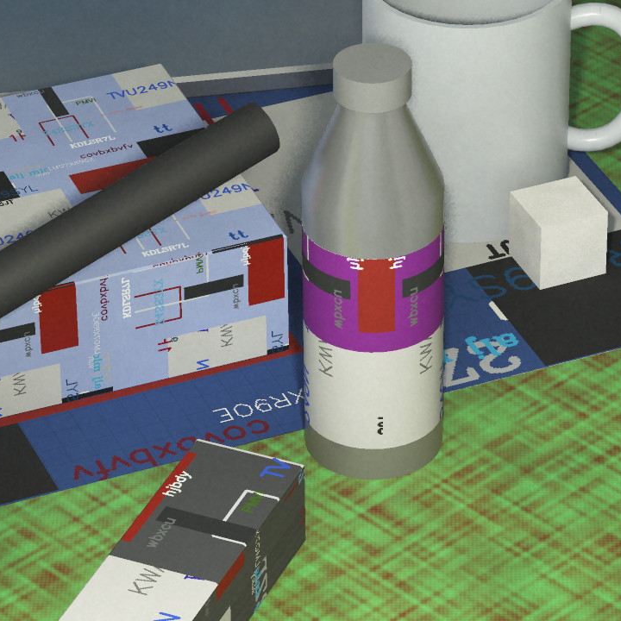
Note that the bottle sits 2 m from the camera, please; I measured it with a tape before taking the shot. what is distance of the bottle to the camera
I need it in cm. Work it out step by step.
Distance ~ 200.0 cm (given)
There's nothing to calculate: the depth is 200.0 cm.
